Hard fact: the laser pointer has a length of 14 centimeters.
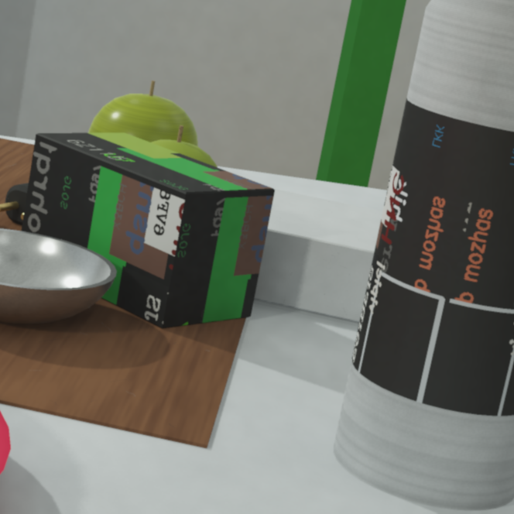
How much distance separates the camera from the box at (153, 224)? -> approximately 73.2 centimeters
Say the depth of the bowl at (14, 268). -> approximately 75.6 centimeters
